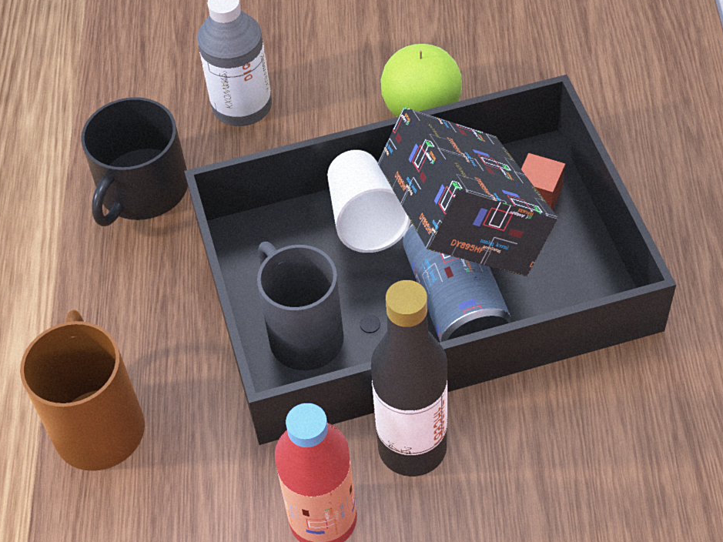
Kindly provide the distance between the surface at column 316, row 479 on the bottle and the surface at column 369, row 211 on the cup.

13.5 inches.

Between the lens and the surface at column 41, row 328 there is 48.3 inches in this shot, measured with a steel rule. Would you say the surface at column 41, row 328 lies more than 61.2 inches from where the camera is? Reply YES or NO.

NO.

